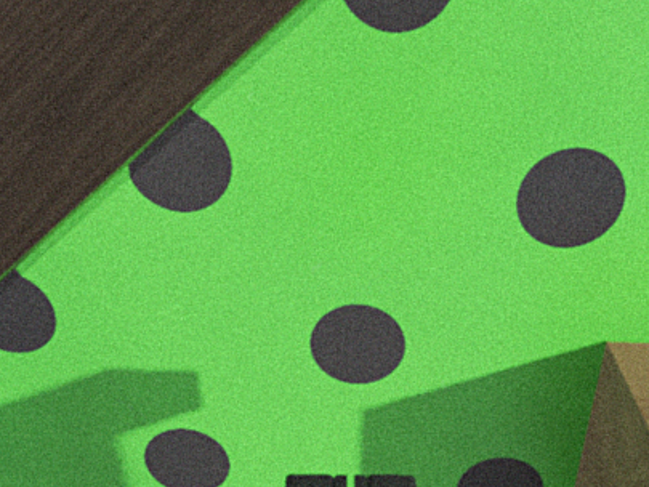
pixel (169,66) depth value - 110.6 centimetres
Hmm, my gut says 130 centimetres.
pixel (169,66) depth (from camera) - 110.6 centimetres
